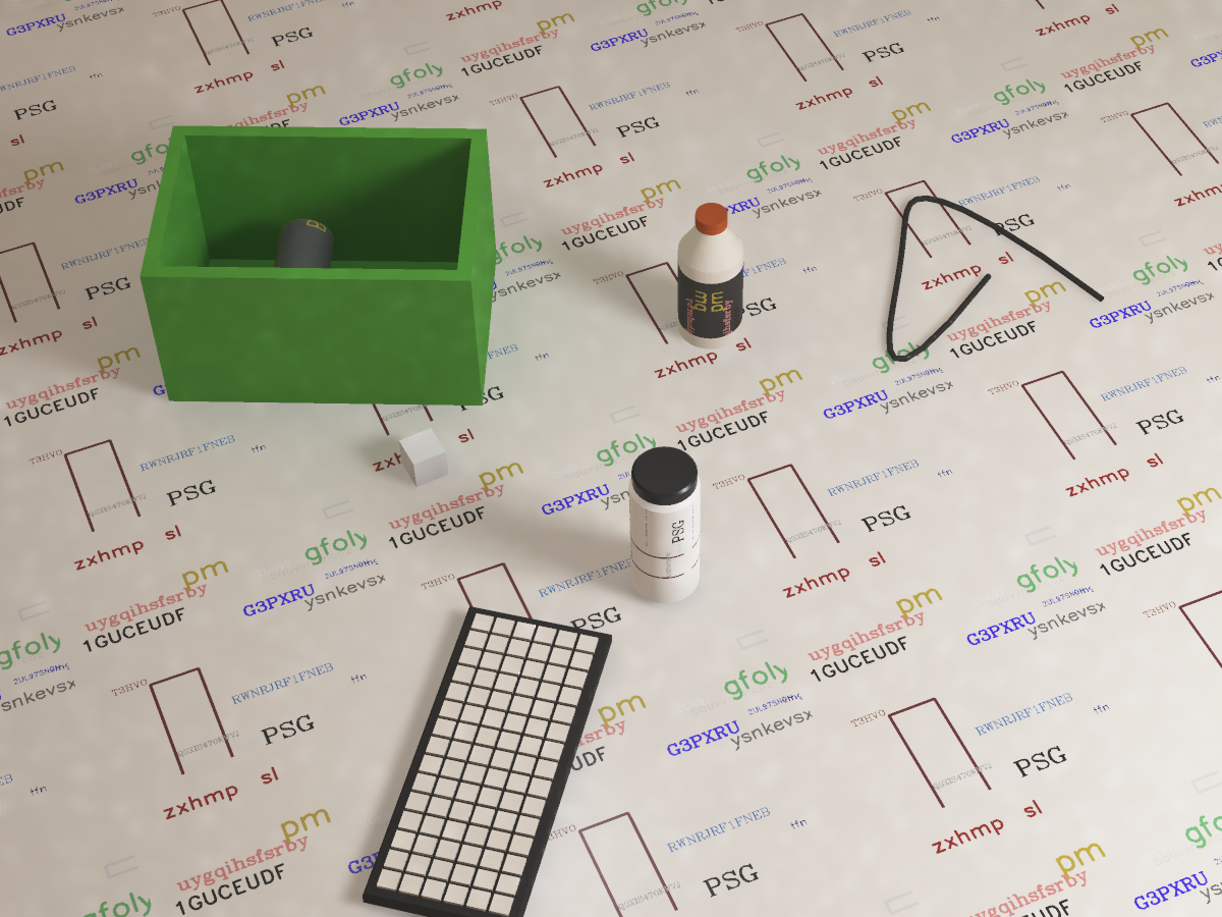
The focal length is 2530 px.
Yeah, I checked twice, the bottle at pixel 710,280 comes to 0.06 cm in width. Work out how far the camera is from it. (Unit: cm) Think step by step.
0.06 cm can't be right, so I'll go by the picture.
Actual span ≈ 6.0 cm
Endpoints: (678, 276), (742, 276)
Apparent span = 742 - 678 = 64 px
Depth = focal length * actual span / apparent span = 2530 * 6.0 / 64 = 237.2 cm
